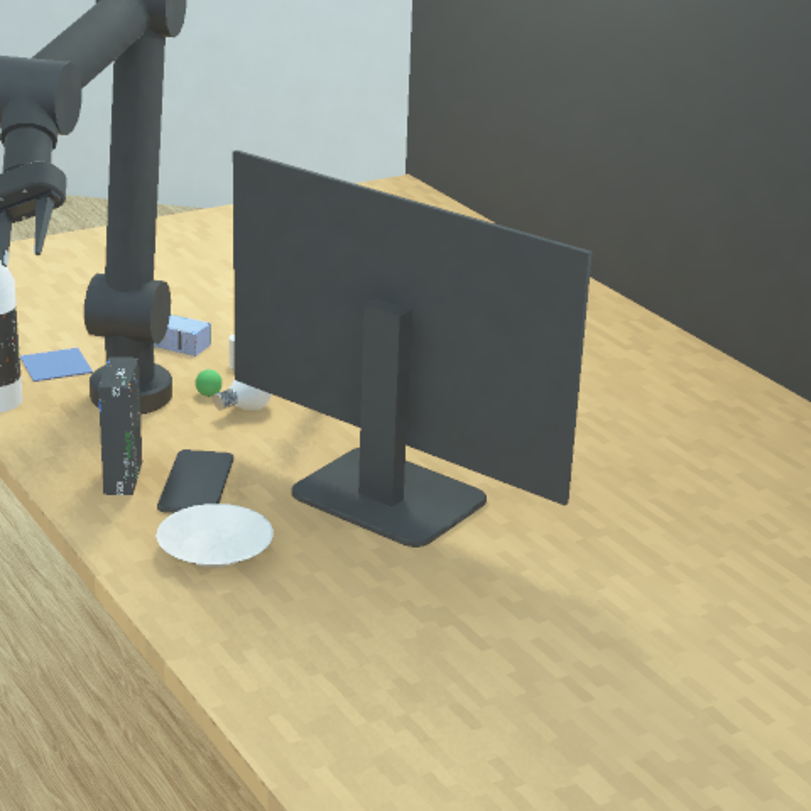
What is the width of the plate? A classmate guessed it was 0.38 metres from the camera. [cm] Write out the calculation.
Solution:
Distance from the camera ~ 210.8 cm
Edges: (157, 535), (272, 535)
Span in pixels = 272 - 157 = 115 px
Focal length ~ 1700 px
Actual span = distance from the camera * span in pixels / focal length = 210.8 * 115 / 1700 = 14.3 cm
